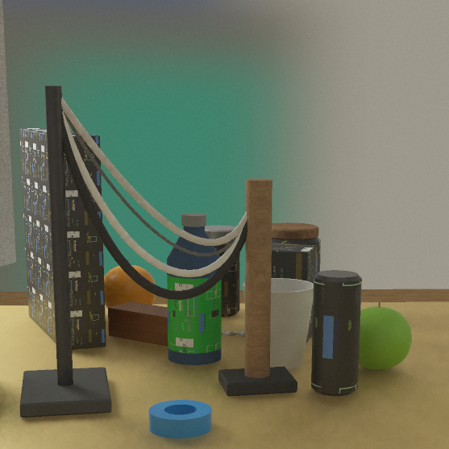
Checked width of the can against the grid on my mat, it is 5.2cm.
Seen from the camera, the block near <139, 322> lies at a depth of 128.5cm.
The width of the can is 5.2cm.
